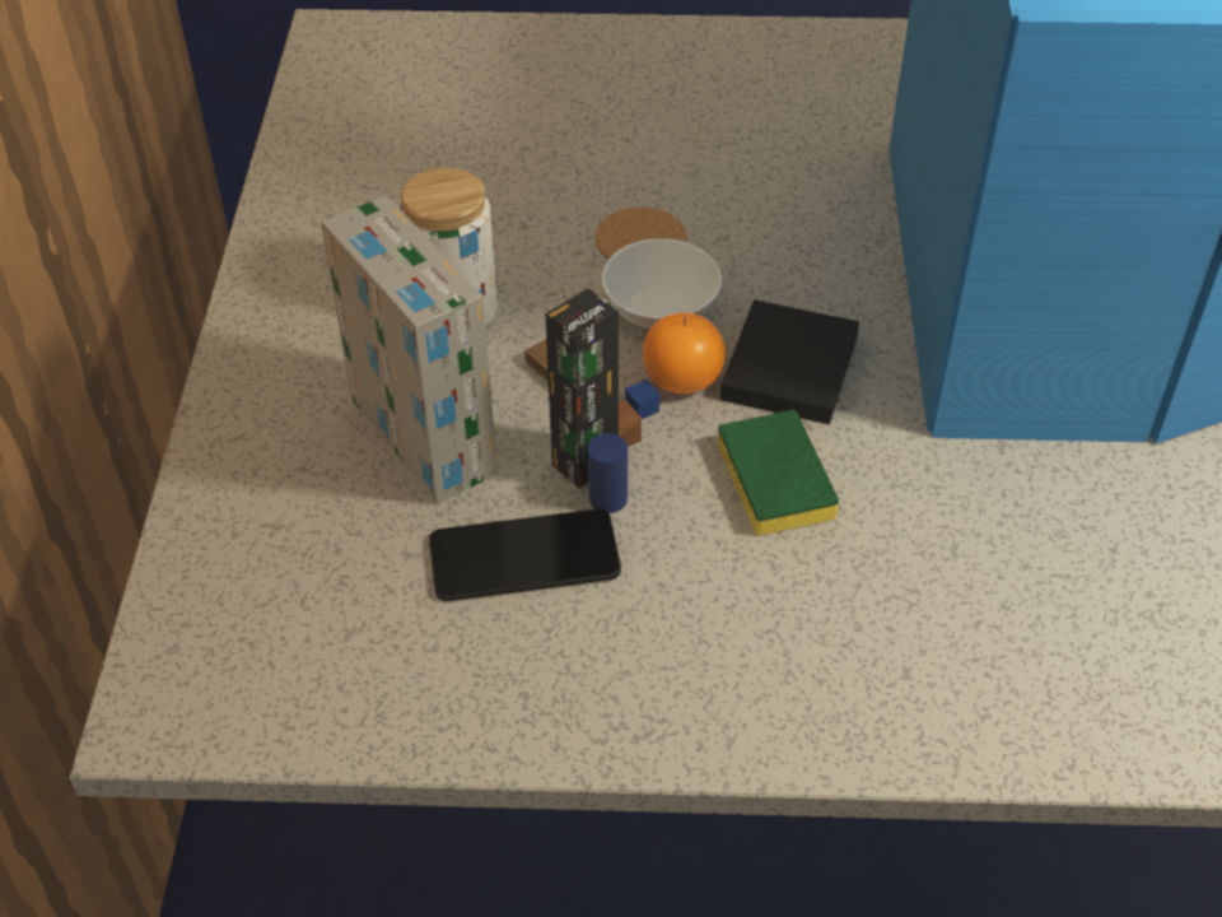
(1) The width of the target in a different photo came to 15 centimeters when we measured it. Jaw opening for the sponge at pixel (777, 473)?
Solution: ~8 centimeters
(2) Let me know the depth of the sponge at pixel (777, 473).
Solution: ~141 centimeters
